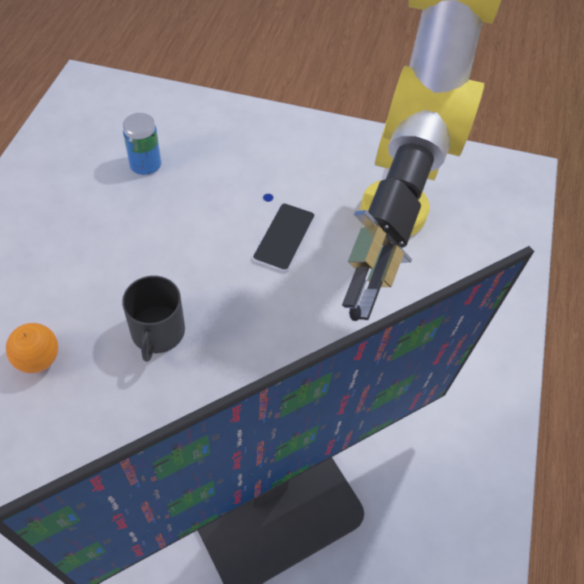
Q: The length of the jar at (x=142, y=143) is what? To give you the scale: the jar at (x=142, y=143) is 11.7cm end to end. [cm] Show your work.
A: Real size = 11.7 cm, as given
There's nothing to calculate: the length is 11.7 cm.
